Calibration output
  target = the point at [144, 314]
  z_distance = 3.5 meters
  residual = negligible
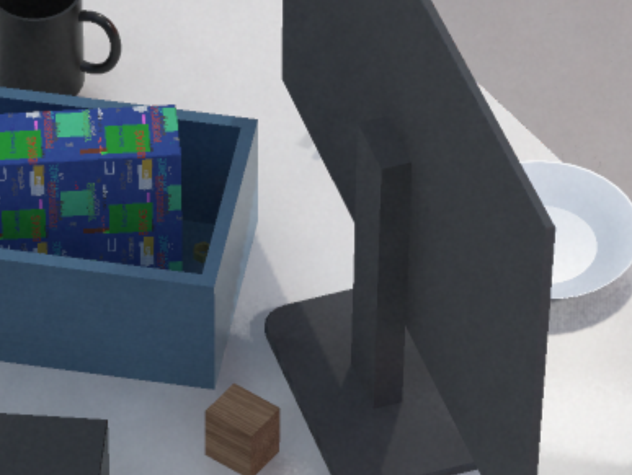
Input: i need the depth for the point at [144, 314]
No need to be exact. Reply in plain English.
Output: You said it's 3.5 meters.
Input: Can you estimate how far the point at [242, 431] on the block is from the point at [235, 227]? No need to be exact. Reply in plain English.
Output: It comes to 0.2 meters.
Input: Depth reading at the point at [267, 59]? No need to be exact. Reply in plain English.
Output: The depth is 3.8 meters.
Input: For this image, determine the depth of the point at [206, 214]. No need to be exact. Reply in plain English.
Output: 3.7 meters.
